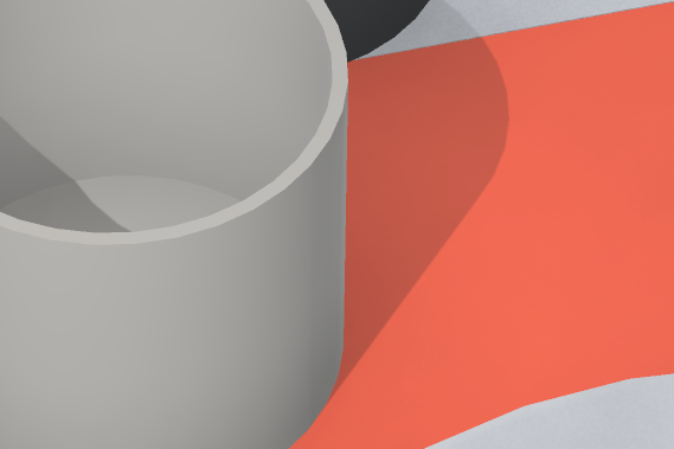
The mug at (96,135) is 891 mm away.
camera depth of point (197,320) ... 808 mm
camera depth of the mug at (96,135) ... 891 mm
